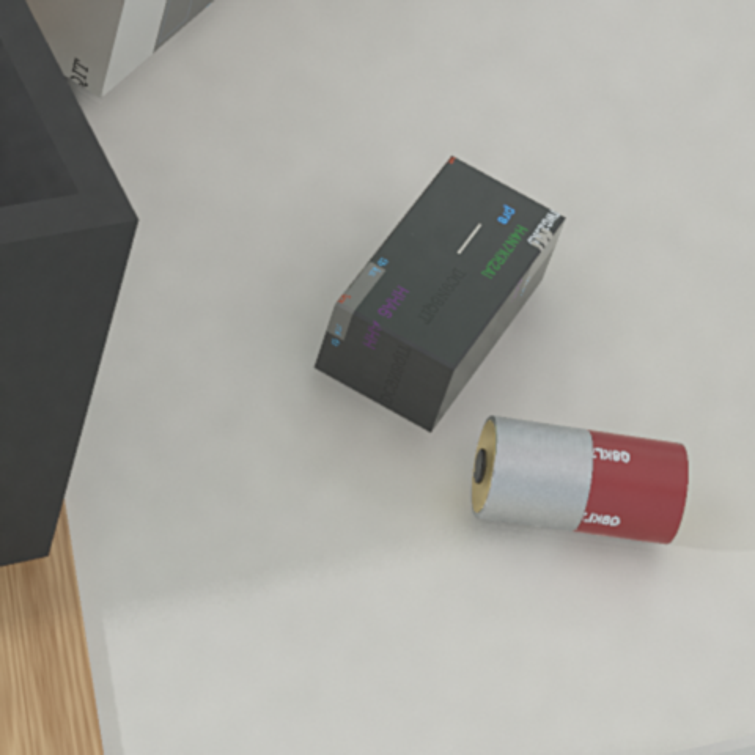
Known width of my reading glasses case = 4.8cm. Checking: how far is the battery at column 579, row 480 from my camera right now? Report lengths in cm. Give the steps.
Physical size ≈ 2.5 cm
Endpoints: (573, 530), (587, 430)
Size in the image = √((587 - 573)² + (530 - 430)²) = 101 px
Focal length ≈ 3810 px
Depth = focal length · physical size / size in the image = 3810 · 2.5 / 101 = 94.3 cm
